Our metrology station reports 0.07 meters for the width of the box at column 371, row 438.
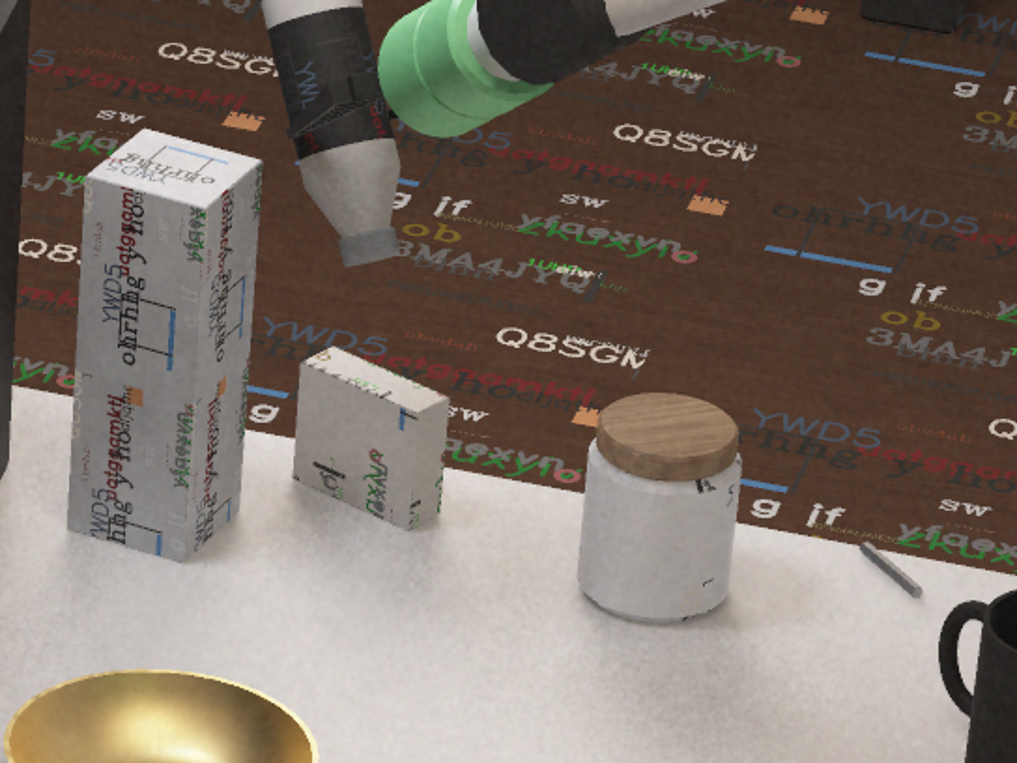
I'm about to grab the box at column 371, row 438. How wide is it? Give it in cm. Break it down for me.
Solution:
Real size ≈ 7.0 cm (as stated)
There's nothing to calculate: the width is 7.0 cm.
